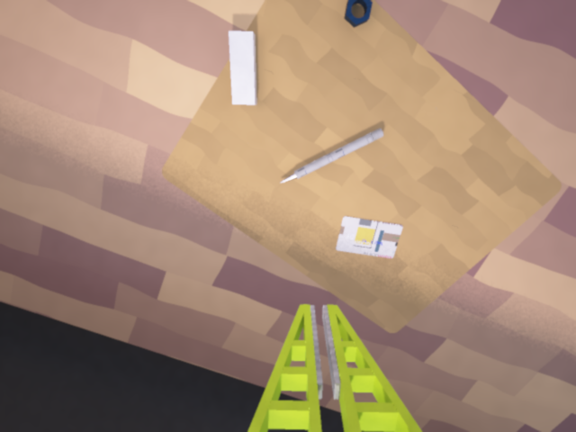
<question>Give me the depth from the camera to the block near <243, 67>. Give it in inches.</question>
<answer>13.2</answer>
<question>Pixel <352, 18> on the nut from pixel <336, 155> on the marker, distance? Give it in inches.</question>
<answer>5.8</answer>
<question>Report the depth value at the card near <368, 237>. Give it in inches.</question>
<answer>16.7</answer>
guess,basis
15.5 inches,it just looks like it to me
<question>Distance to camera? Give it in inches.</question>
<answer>16.7</answer>
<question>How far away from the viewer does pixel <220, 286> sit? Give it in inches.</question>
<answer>18.2</answer>
